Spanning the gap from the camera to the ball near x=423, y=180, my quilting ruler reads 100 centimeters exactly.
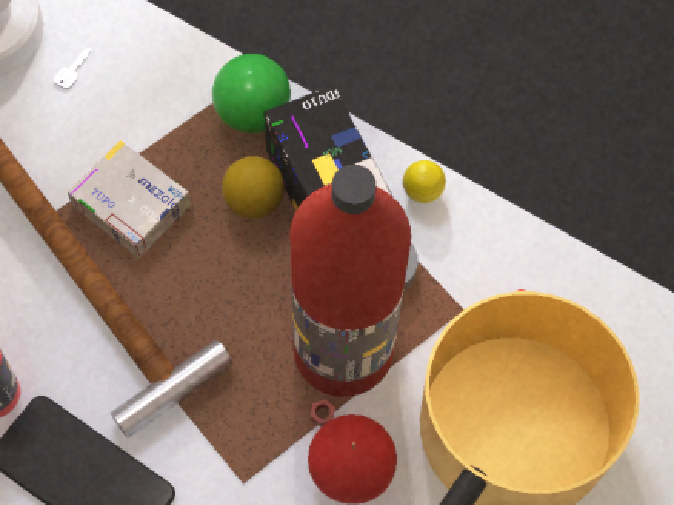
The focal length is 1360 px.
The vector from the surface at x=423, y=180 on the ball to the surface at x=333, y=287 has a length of 23.4 centimeters.
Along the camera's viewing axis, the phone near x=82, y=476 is 92.6 centimeters out.
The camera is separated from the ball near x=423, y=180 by 100 centimeters.
